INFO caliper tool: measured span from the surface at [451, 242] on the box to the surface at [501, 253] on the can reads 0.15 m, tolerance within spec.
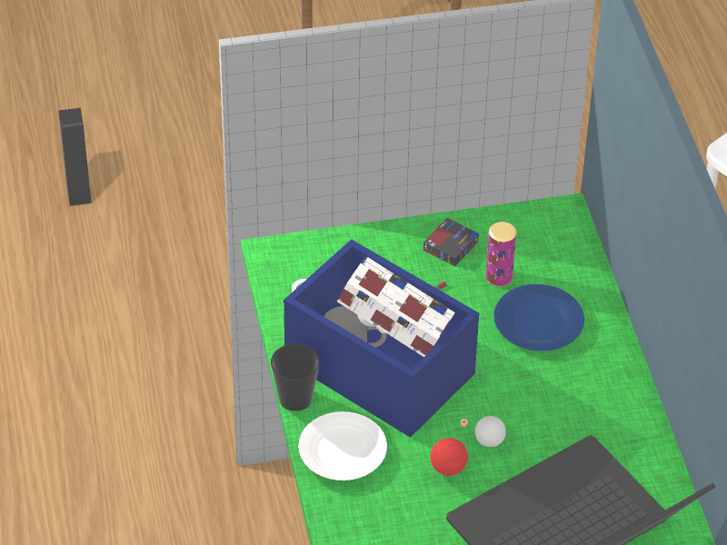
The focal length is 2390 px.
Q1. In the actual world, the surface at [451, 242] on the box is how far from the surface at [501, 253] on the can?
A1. 0.15 m

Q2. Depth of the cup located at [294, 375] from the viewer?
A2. 4.43 m

